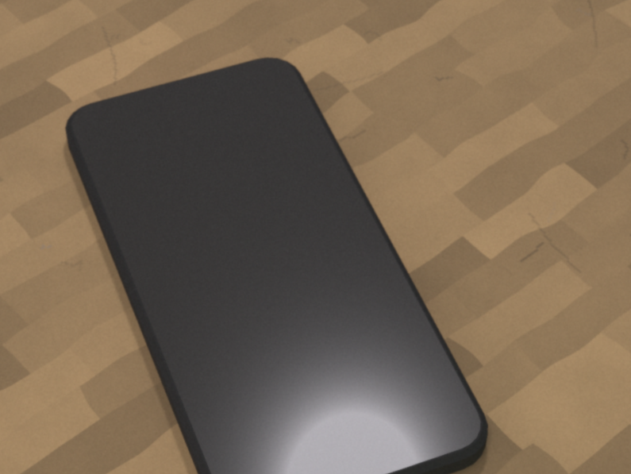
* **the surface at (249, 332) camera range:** 42 centimetres.
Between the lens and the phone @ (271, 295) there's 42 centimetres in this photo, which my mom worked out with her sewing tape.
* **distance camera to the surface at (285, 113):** 46 centimetres.
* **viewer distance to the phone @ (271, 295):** 42 centimetres.
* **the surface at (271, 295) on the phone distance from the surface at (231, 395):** 3 centimetres.
